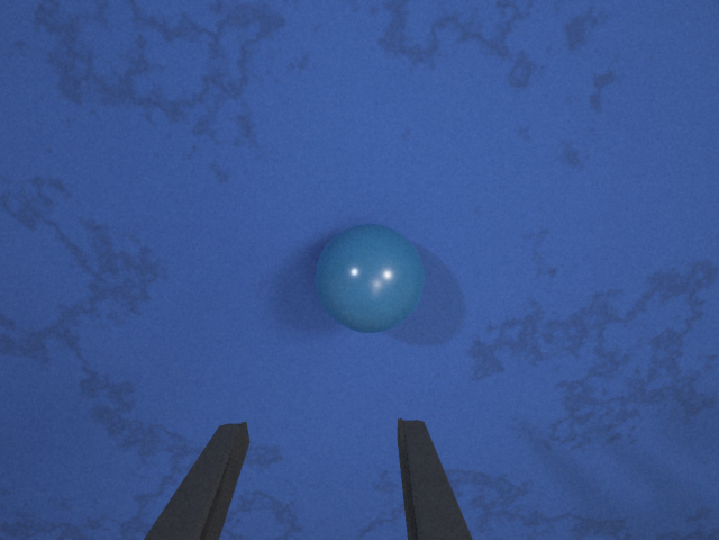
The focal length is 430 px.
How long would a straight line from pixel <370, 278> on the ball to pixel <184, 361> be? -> 153 millimeters
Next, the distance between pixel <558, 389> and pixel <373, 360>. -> 130 millimeters
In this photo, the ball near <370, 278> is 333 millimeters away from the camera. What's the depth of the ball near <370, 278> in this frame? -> 333 millimeters
